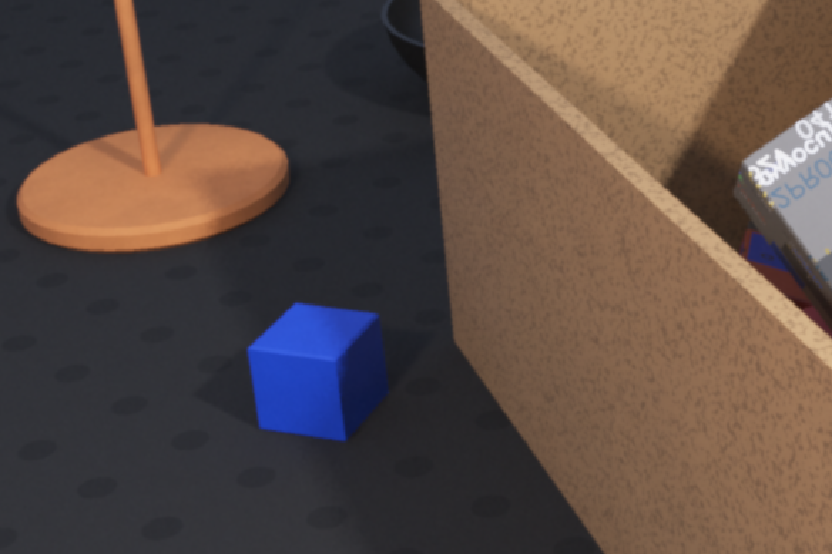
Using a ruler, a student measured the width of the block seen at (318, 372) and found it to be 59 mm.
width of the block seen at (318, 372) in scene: 59 mm
